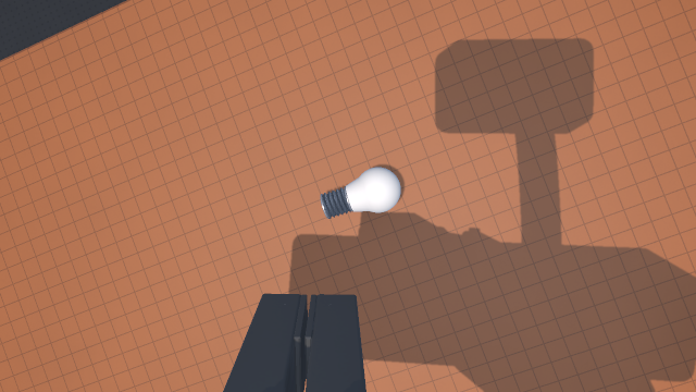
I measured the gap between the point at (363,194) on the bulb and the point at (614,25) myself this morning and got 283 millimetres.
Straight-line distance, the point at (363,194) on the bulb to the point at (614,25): 283 millimetres.
